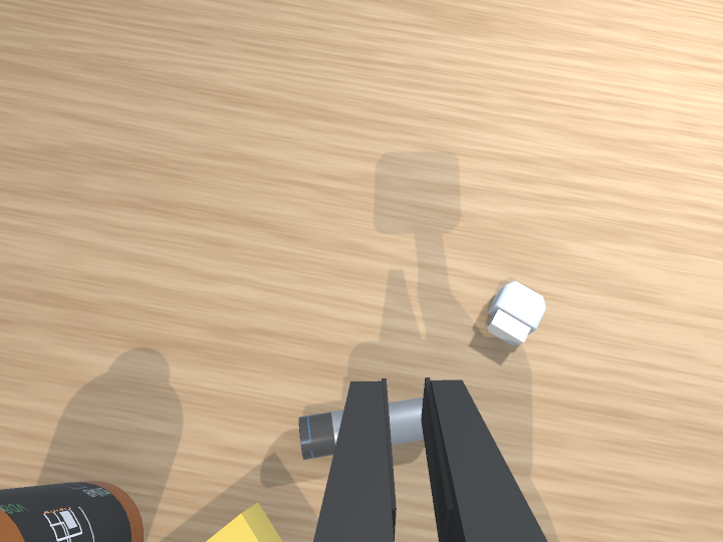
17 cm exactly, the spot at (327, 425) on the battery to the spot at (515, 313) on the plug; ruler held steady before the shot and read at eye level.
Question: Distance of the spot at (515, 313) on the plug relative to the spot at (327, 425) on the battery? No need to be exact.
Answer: 17 cm

